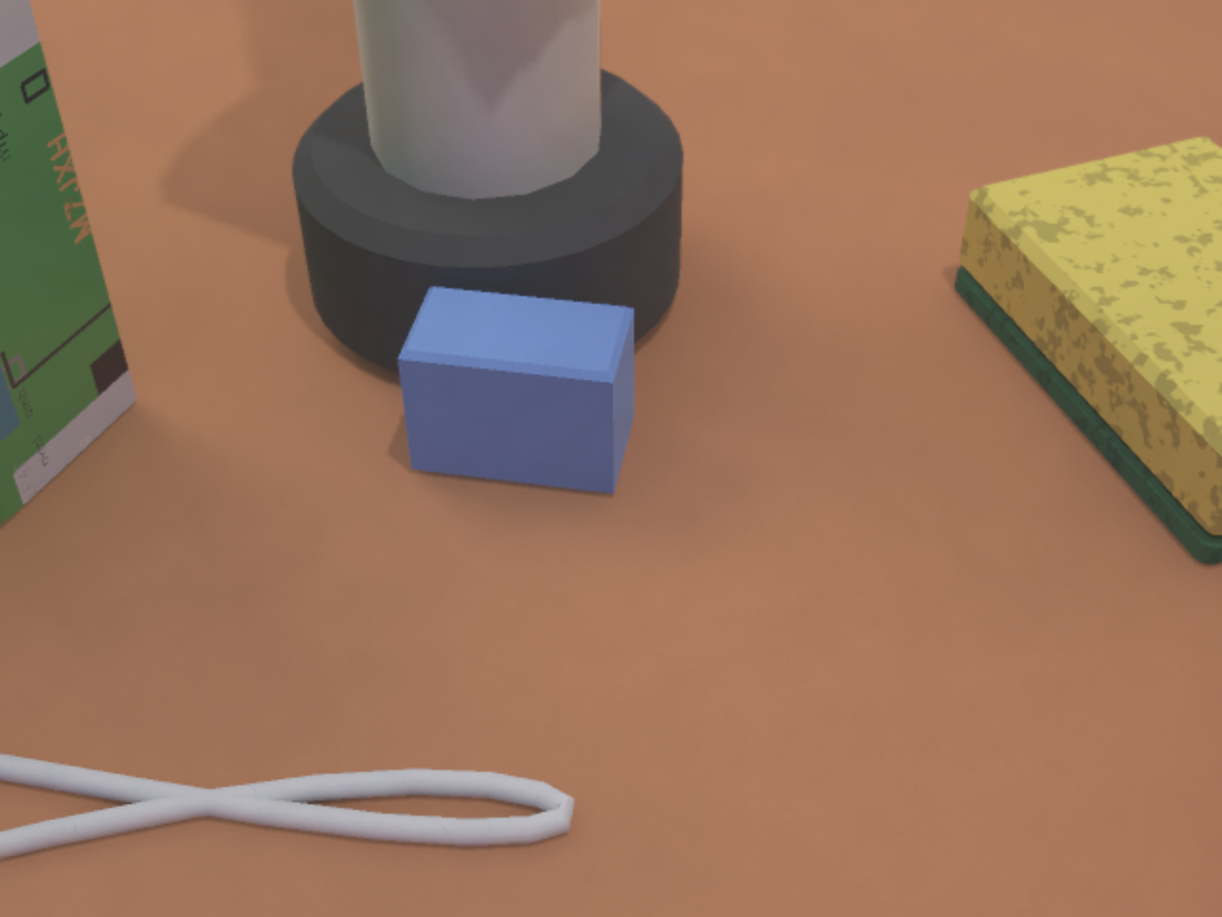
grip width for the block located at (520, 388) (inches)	1.6
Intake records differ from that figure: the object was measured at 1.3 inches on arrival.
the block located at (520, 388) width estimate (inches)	1.3
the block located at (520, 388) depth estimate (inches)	8.6
